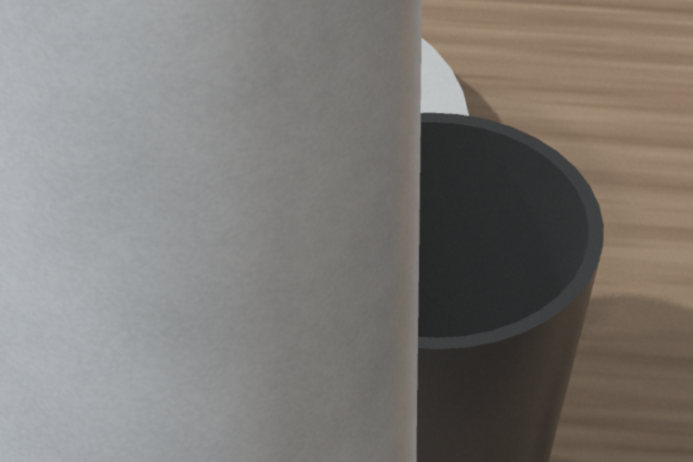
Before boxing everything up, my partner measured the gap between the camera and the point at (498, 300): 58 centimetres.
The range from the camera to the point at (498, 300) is 58 centimetres.
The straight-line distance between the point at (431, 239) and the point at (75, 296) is 26.8 centimetres.
